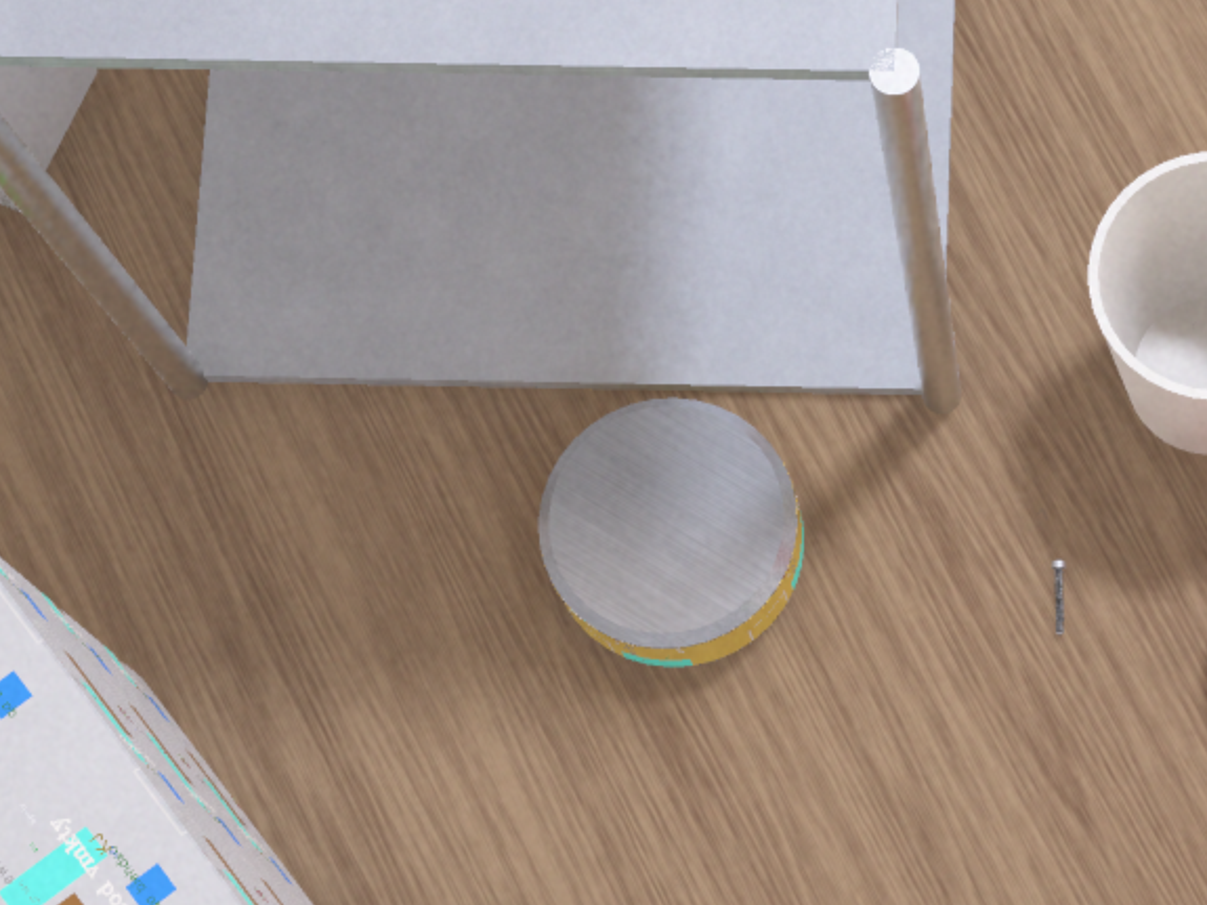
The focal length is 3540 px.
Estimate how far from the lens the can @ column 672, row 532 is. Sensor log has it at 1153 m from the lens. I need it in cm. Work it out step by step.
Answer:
1153 m can't be right, so I'll go by the picture.
Real size: about 8.4 cm
Endpoints: (552, 584), (790, 482)
Size in the image = sqrt((790 - 552)^2 + (584 - 482)^2) = 259 px
Depth = focal length * real size / size in the image = 3540 * 8.4 / 259 = 114.8 cm
